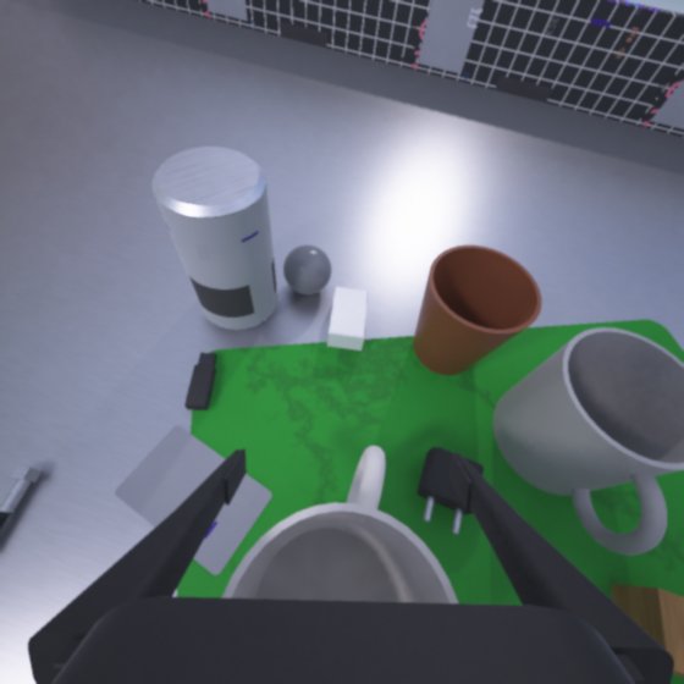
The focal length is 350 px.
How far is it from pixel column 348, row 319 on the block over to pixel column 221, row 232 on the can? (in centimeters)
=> 11.9
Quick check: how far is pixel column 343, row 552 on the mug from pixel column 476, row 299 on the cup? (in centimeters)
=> 20.9
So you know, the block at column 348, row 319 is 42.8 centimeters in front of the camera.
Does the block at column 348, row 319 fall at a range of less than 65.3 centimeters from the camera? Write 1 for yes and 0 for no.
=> 1
